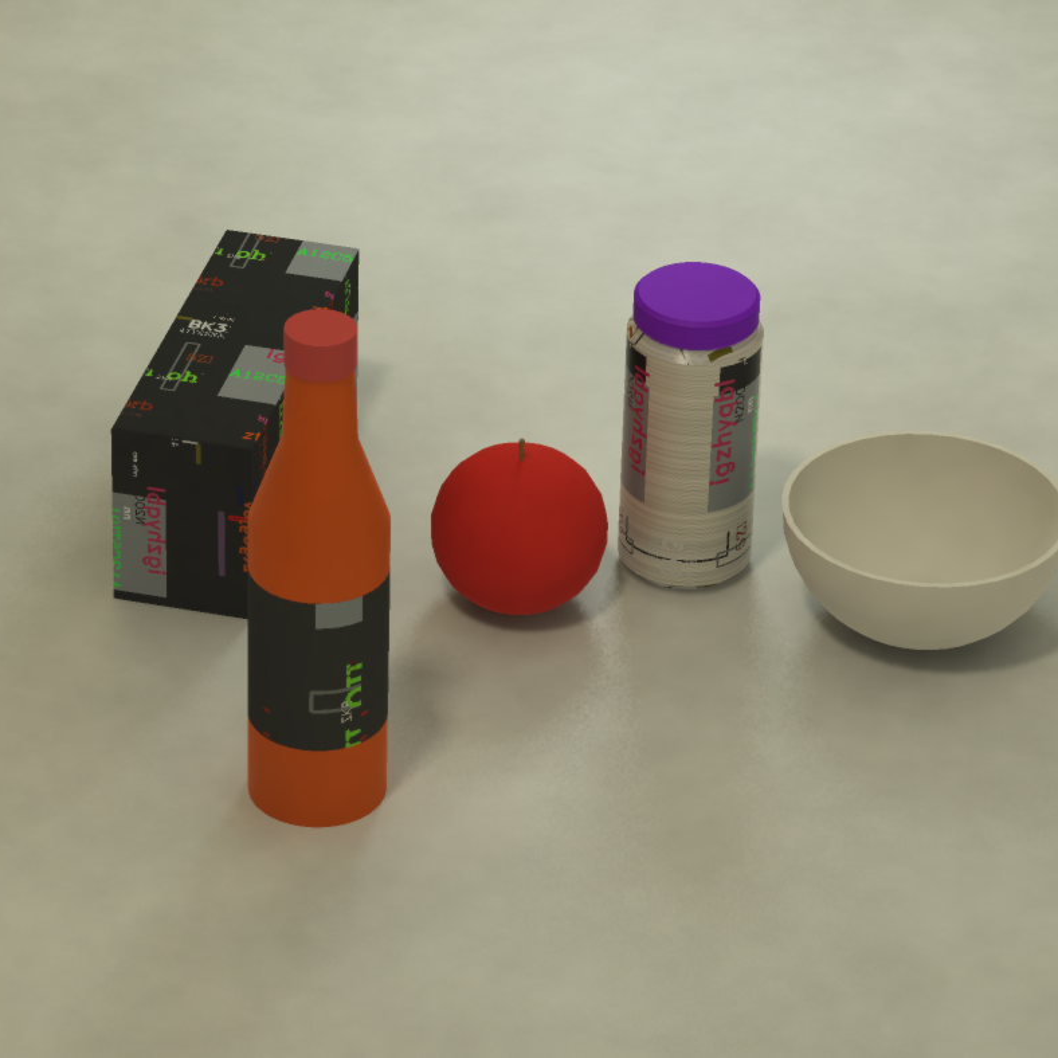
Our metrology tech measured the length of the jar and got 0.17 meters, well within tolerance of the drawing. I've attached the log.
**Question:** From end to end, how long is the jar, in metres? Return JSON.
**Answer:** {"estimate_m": 0.17}

